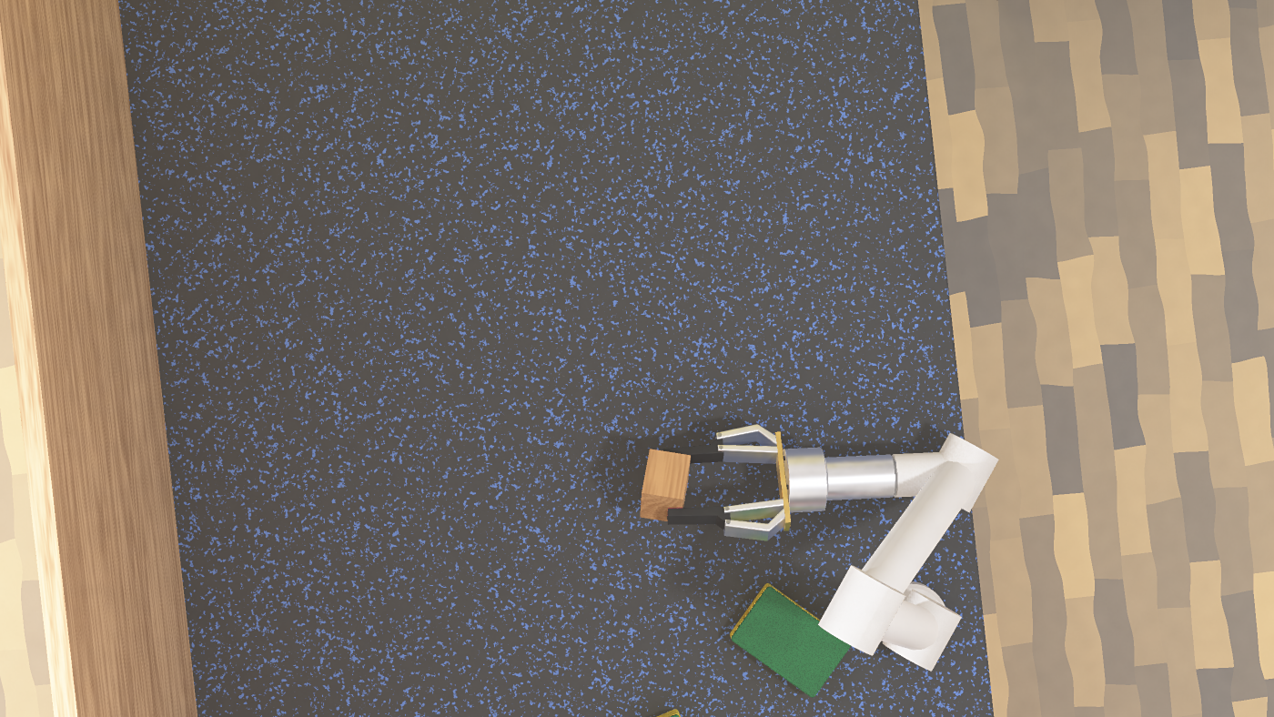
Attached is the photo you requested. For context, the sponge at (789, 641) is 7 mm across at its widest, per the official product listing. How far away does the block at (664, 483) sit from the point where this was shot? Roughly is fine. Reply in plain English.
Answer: 226 cm.
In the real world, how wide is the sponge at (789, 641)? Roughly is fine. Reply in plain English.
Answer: About 7 cm, going by the photo. Is 7 mm a typo?
